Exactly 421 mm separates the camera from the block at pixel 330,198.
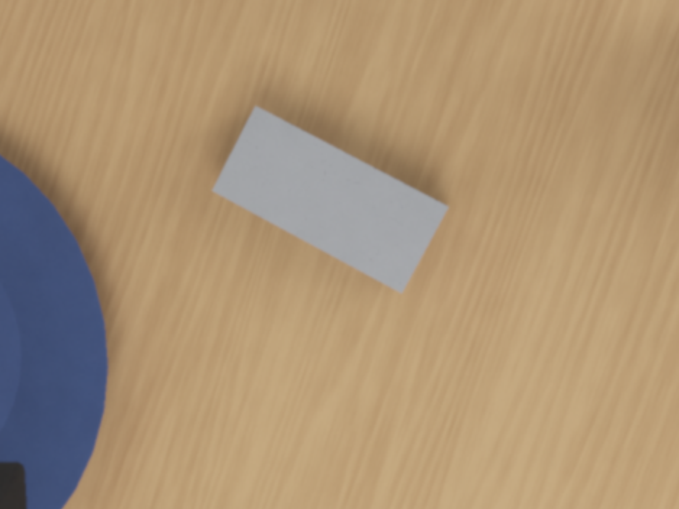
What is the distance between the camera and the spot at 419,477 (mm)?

~453mm.

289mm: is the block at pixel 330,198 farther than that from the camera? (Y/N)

Y.

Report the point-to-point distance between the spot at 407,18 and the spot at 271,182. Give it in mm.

~106mm.

